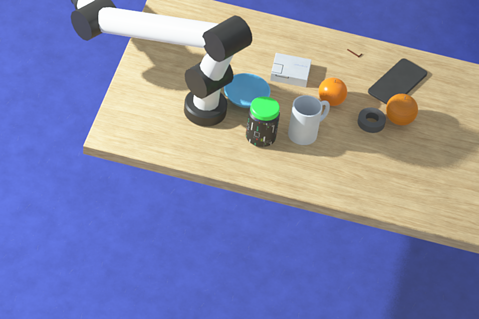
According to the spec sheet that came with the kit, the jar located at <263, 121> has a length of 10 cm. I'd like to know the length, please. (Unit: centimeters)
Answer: 10 cm
